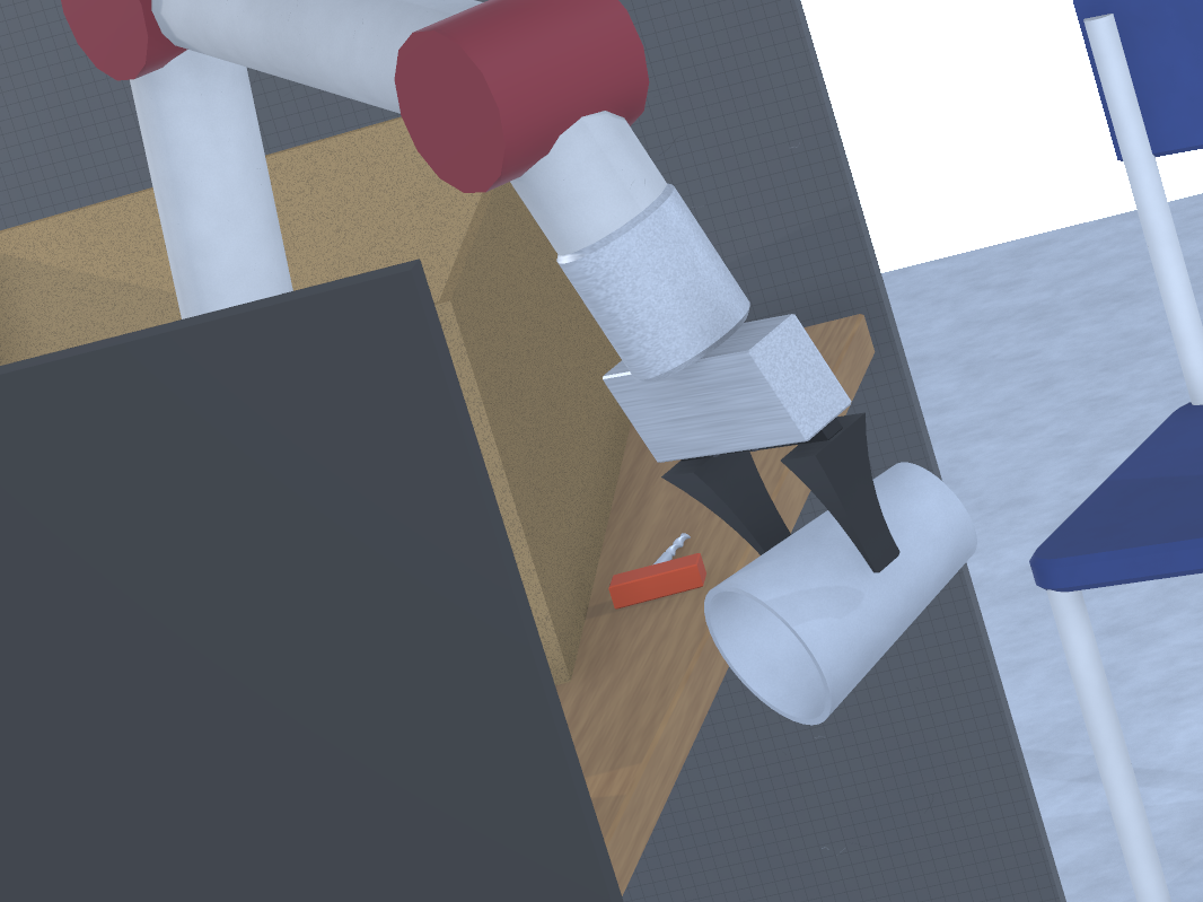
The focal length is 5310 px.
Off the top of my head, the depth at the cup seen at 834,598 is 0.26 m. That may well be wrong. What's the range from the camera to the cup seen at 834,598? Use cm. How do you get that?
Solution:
True span ≈ 12.3 cm
Edges: (742, 681), (942, 480)
Span in the image = √((942 - 742)² + (681 - 480)²) = 284 px
Depth = focal length · true span / span in the image = 5310 · 12.3 / 284 = 230.0 cm
